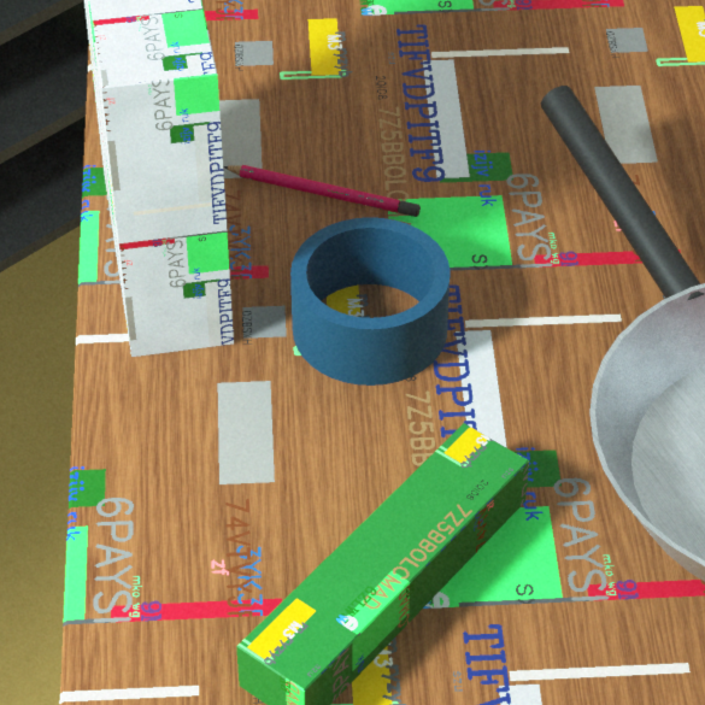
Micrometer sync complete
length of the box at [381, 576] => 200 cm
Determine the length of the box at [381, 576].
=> I think there's been a mix-up: it looks like 200 millimeters, not 200 cm.
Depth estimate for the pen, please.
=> 1379 millimeters
